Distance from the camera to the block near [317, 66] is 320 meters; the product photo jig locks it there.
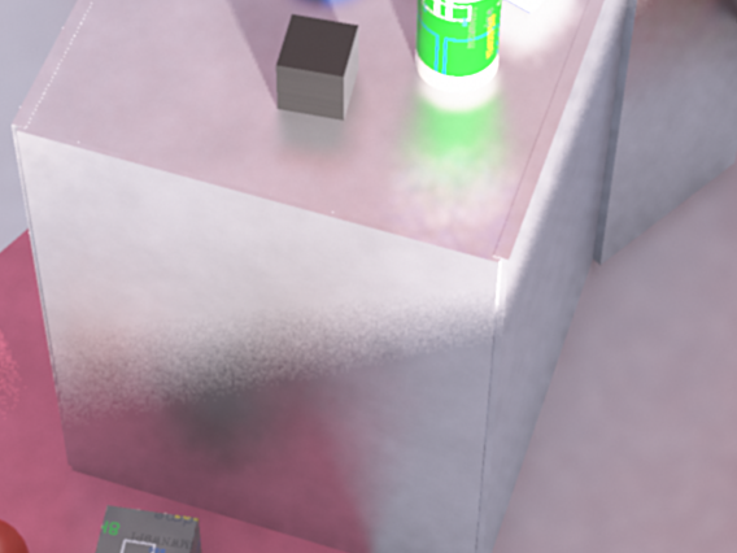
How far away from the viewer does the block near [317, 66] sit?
About 1.62 meters, going by the photo. Is 320 meters a typo?
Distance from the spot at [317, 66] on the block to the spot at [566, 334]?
around 0.51 meters
